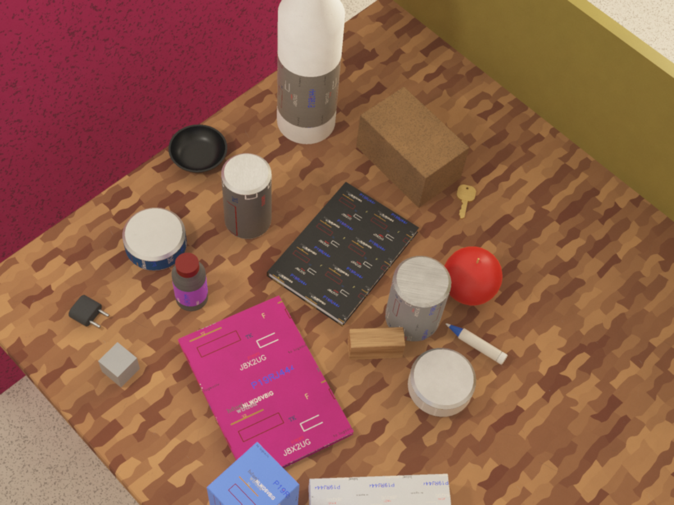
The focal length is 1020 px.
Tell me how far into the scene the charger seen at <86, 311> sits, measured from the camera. 1.34 m.
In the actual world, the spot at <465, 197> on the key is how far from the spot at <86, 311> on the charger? 0.56 m.
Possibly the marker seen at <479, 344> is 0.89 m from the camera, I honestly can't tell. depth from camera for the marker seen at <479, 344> 1.35 m.
